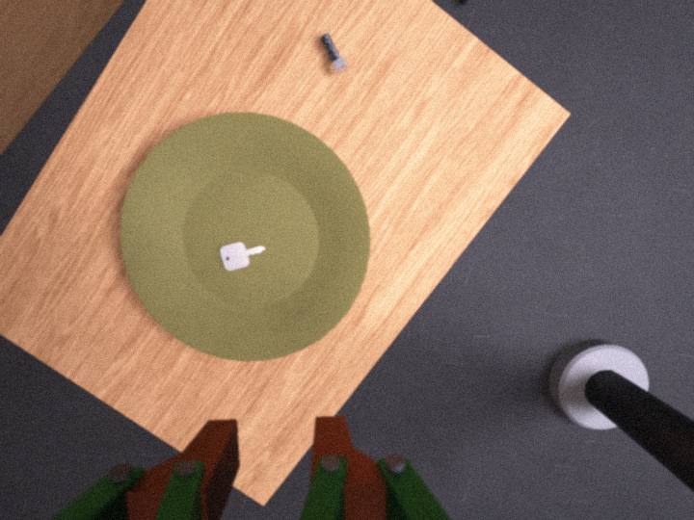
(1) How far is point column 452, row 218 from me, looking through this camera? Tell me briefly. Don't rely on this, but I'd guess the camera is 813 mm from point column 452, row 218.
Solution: 385 mm from the camera.
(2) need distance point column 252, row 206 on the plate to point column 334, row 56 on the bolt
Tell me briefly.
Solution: Around 158 mm.
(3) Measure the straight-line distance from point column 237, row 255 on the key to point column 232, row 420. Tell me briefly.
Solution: Roughly 282 mm in a straight line.
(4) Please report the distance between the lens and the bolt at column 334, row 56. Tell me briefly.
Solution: Around 353 mm.
